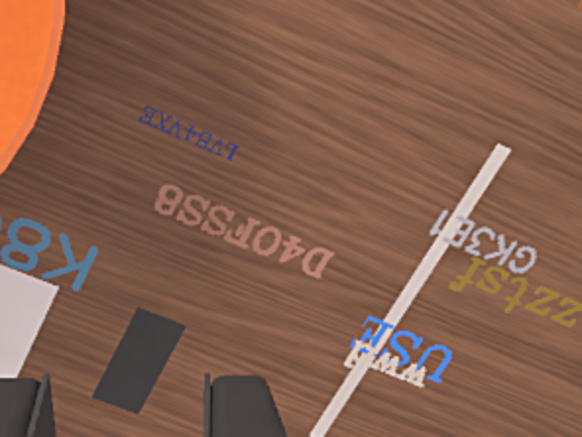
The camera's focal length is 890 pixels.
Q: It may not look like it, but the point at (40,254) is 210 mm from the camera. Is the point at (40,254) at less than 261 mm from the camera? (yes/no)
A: yes
